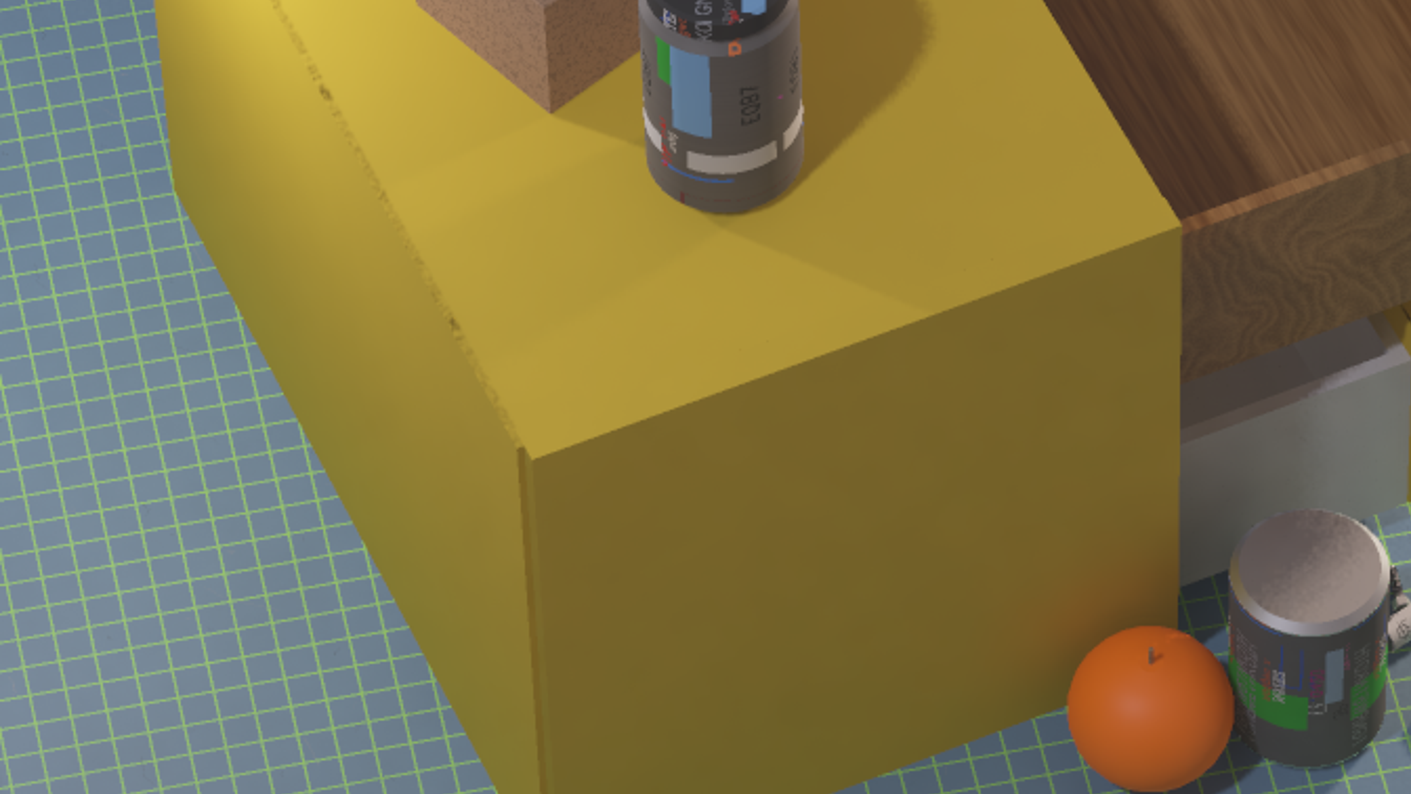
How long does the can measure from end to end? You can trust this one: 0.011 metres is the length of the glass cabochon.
0.13 metres
